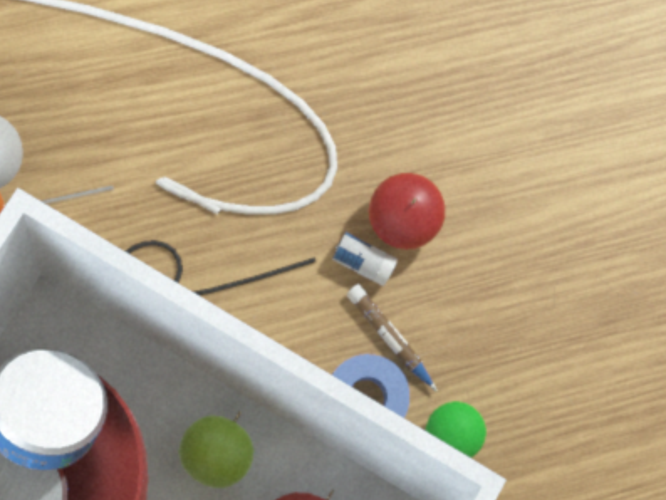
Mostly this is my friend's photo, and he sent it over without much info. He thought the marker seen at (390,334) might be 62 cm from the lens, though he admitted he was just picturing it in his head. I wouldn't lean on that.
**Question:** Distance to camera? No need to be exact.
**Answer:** I'd say 135 cm.

